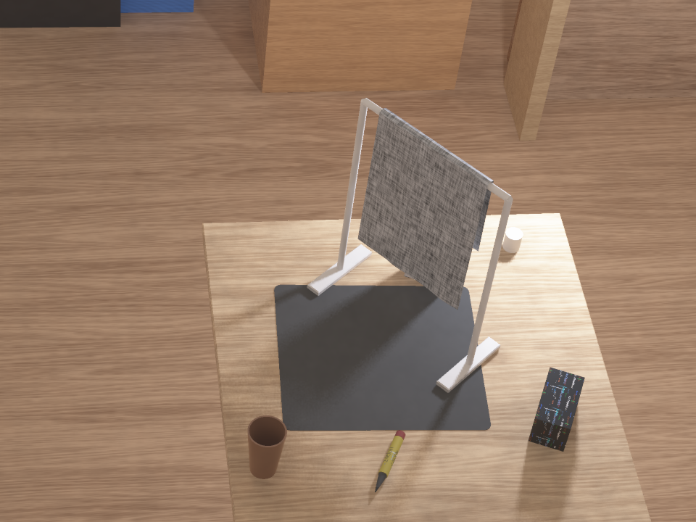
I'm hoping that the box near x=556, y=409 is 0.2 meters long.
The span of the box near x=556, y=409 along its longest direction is 0.14 meters.
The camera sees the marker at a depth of 3.15 meters.
